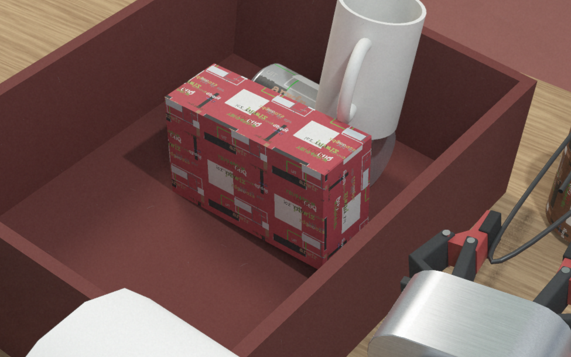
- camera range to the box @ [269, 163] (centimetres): 93.2
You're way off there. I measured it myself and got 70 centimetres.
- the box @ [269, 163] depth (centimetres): 70
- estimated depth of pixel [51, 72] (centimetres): 72.2
